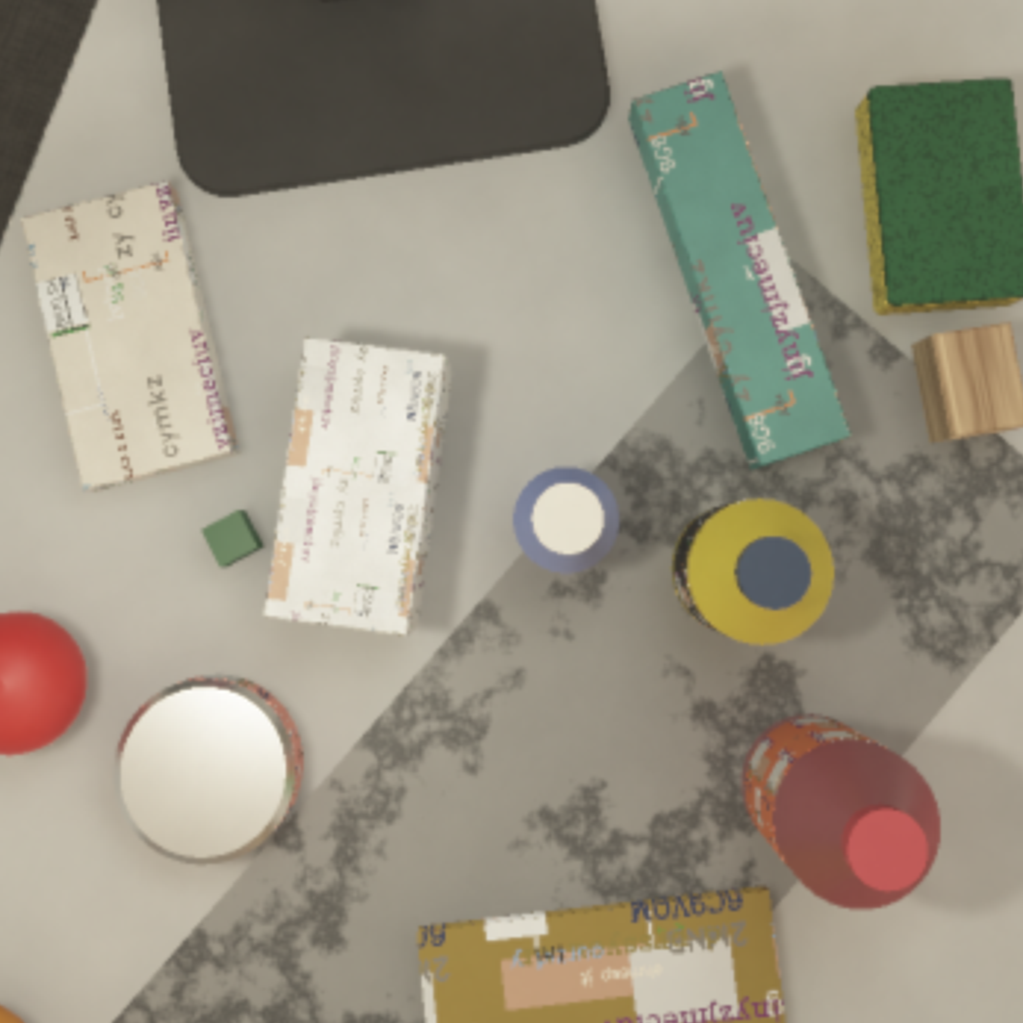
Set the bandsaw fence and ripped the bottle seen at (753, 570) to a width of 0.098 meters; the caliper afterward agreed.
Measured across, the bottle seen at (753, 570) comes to 0.098 meters.
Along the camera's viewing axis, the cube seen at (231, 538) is 1.101 meters out.
